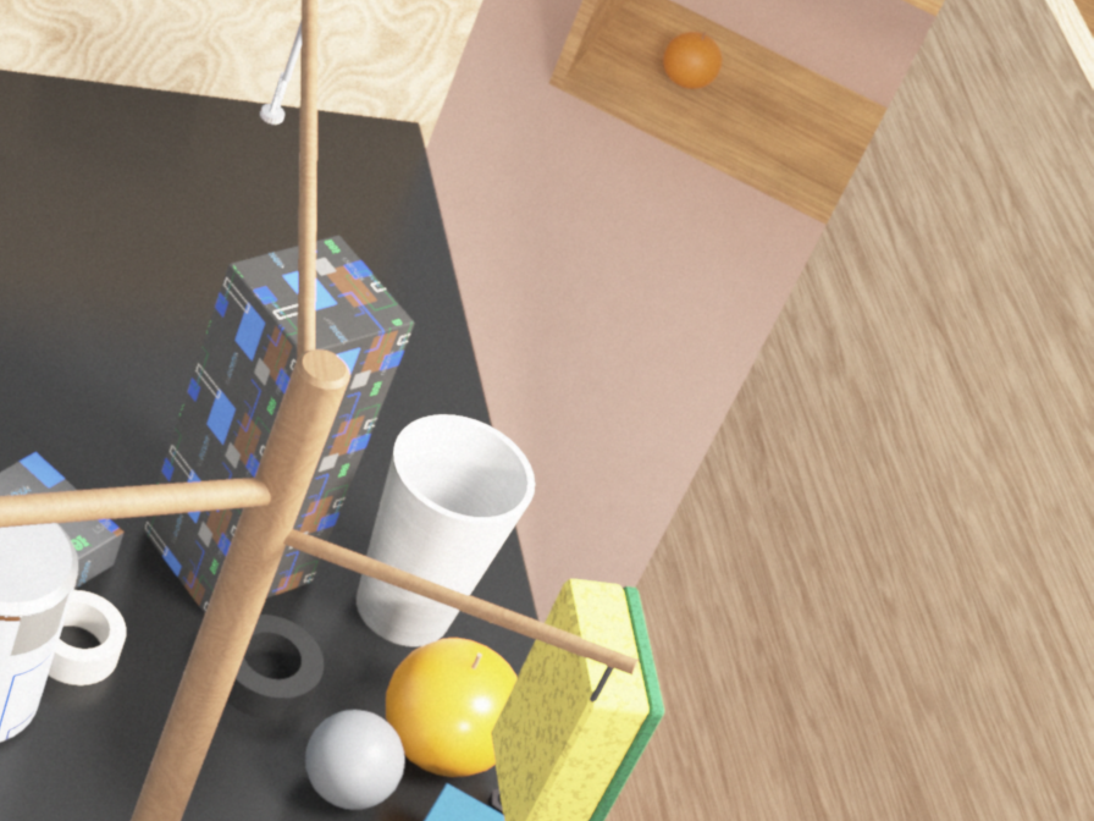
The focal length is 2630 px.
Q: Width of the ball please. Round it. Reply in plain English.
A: That'd be about 5cm.
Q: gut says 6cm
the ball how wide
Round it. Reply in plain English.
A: It's about 5cm across.
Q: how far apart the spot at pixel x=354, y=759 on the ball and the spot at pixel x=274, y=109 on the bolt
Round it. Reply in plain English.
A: That's roughly 38cm.
